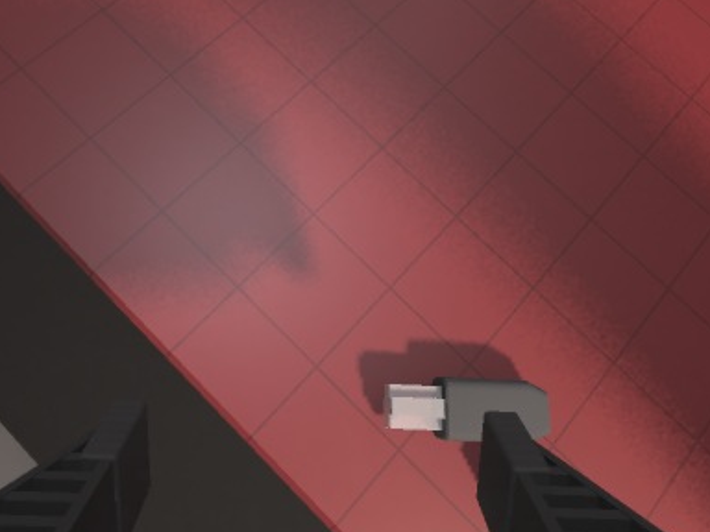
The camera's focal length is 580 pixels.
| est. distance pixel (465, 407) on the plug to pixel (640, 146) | 11.6 centimetres |
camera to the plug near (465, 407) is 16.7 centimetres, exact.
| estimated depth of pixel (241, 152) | 18.2 centimetres |
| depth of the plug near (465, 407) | 16.7 centimetres |
